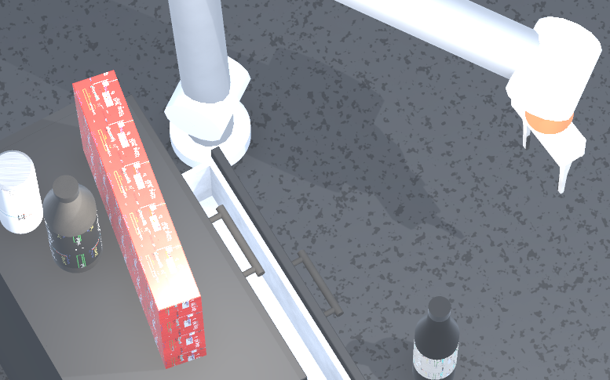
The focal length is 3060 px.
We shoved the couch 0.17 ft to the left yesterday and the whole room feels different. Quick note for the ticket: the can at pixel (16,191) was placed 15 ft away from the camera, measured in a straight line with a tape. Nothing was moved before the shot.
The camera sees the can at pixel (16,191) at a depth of 15 ft.
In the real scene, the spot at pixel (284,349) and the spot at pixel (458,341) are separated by 2 ft, point to point.
